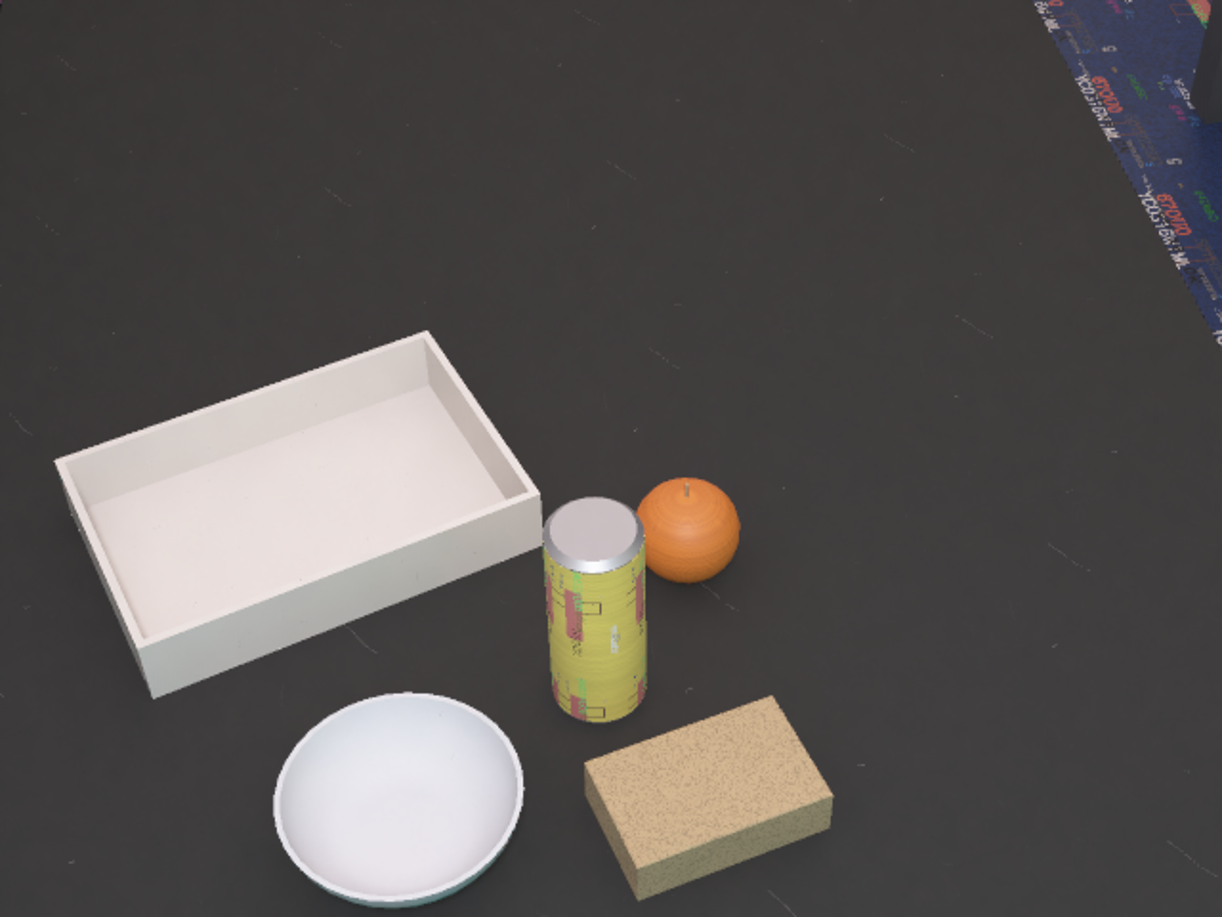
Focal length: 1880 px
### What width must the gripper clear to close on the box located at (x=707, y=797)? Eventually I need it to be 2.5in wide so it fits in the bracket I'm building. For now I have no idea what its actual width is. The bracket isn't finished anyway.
3in

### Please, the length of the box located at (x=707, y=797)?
4.5in

